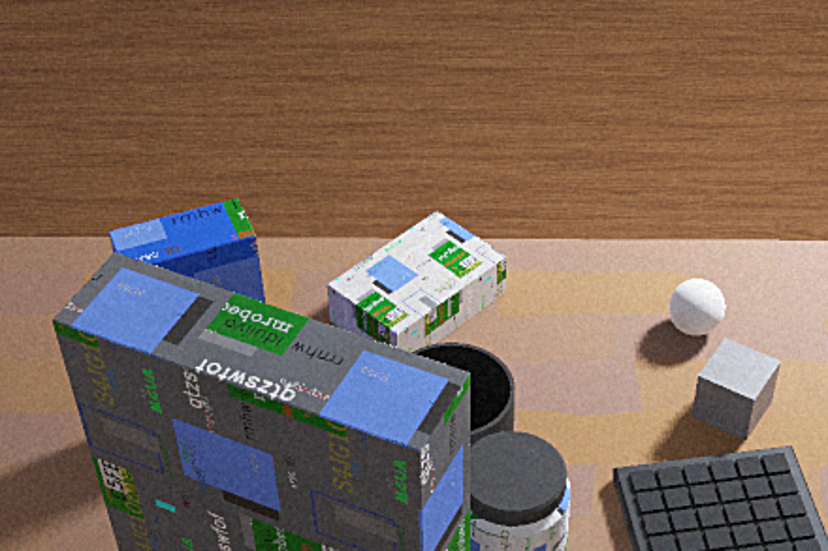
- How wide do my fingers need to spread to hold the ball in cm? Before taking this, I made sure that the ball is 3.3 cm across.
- 3.3 cm.
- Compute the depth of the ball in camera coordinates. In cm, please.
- 94.1 cm.
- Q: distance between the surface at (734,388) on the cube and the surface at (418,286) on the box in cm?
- 20.3 cm.
